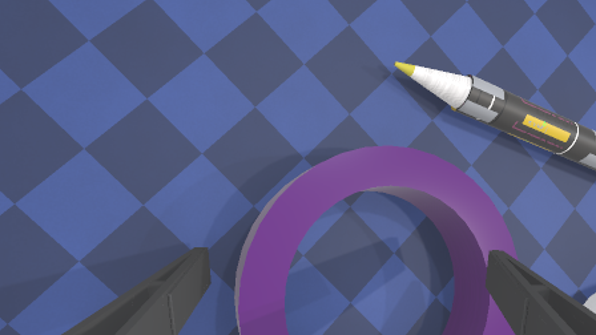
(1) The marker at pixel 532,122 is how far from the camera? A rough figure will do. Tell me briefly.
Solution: I'd say 17 cm.
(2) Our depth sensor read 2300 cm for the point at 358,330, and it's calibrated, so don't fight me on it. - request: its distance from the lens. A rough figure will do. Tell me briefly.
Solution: 2300 cm can't be right. It looks like about 16 cm.
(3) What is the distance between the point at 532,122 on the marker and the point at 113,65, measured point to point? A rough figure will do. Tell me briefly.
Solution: Around 16 cm, point to point.
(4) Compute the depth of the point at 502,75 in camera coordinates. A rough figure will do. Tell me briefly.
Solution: Around 19 cm.
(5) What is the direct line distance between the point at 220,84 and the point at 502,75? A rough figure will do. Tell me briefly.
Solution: Around 13 cm.
